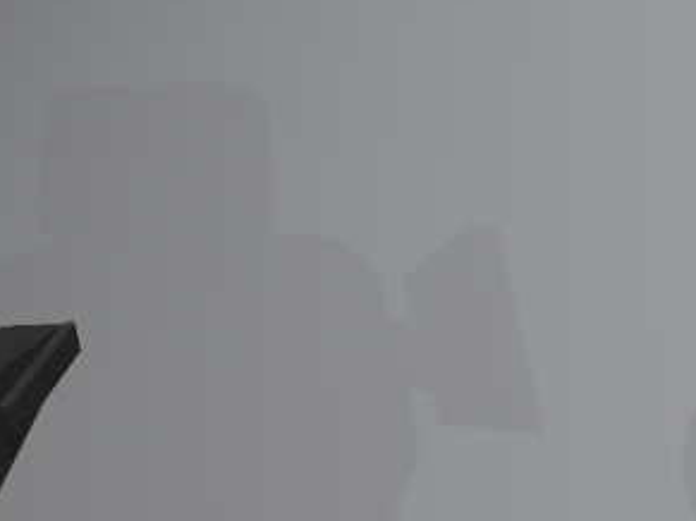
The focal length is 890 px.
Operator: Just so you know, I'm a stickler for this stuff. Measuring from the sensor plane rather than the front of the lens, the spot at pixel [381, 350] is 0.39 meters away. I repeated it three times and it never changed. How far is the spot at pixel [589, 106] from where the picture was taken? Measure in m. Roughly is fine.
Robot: About 0.39 meters.
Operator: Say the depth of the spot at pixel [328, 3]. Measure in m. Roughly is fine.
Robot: About 0.53 meters.
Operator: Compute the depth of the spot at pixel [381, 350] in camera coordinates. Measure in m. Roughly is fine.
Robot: 0.39 meters.
